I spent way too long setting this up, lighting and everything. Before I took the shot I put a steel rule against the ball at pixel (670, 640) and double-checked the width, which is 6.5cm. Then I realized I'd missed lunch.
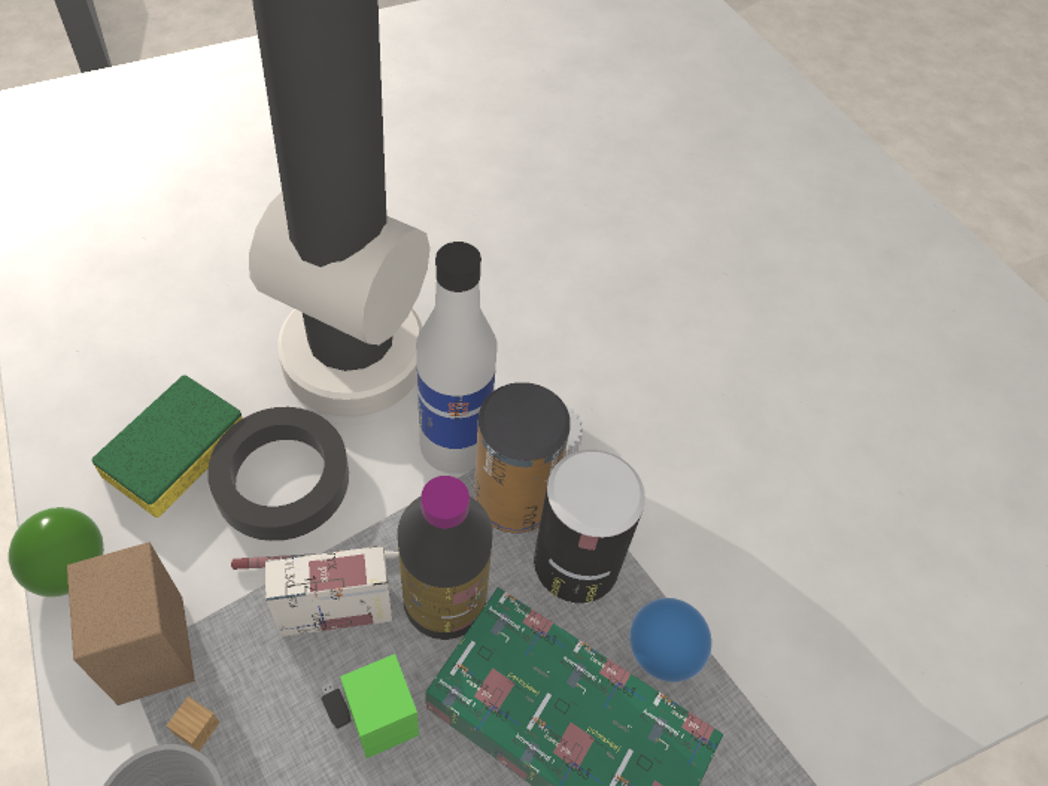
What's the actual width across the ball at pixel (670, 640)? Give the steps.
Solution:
True size = 6.5 cm (from the question)
There's nothing to calculate: the width is 6.5 cm.
